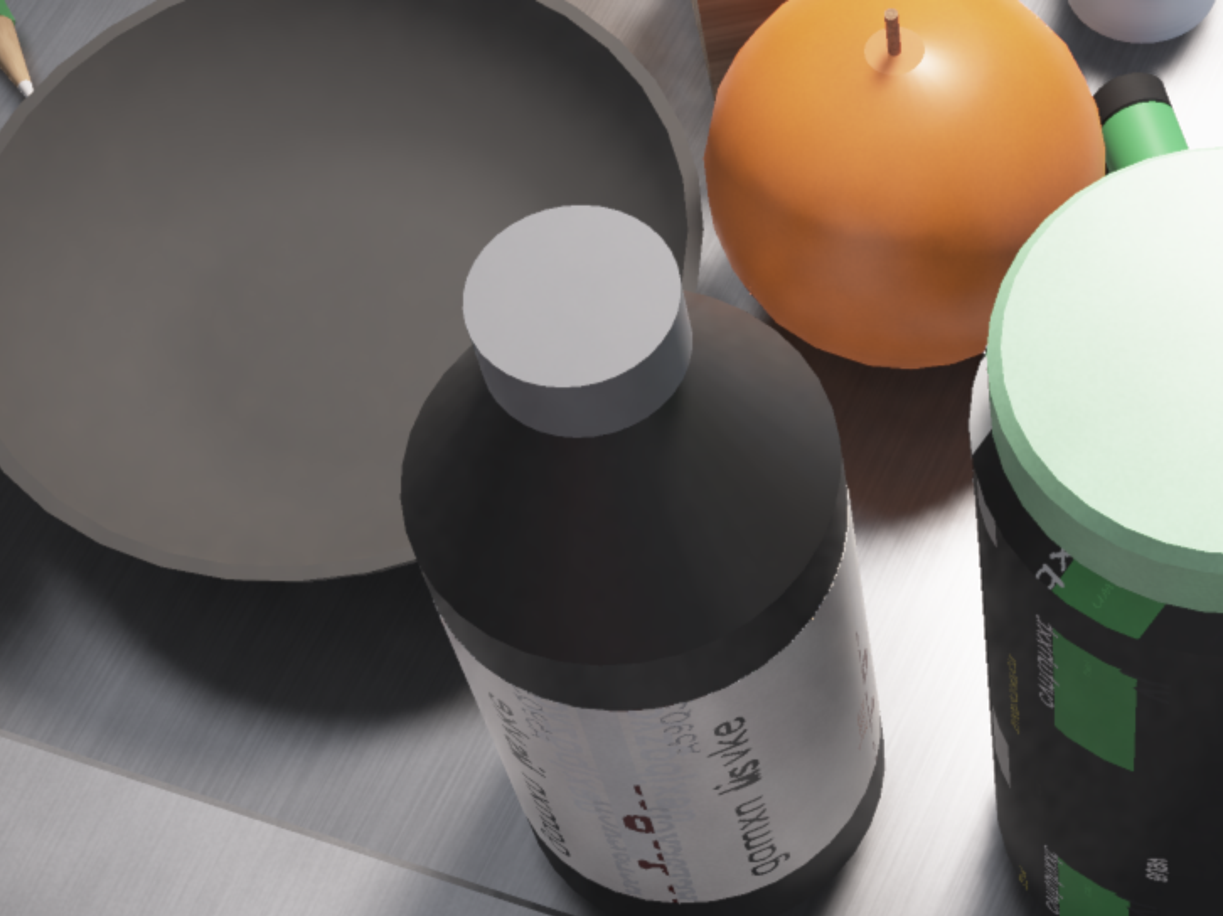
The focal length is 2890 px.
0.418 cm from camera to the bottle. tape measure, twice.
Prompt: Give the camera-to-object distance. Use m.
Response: About 0.418 meters, going by the photo. Is 0.418 cm a typo?

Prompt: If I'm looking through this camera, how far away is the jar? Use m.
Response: 0.38 meters.

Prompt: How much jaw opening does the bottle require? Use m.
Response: 0.065 meters.

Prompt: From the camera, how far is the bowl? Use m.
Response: 0.582 meters.

